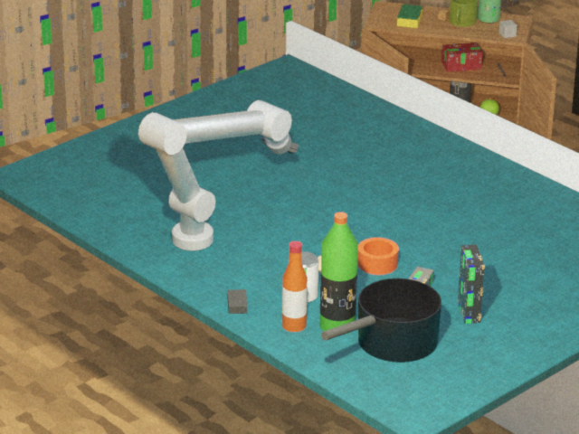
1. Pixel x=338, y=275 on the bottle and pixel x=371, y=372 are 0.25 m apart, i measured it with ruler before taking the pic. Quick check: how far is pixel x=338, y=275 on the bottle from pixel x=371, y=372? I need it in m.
0.25 m.
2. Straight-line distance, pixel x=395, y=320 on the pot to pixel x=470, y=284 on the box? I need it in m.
0.21 m.
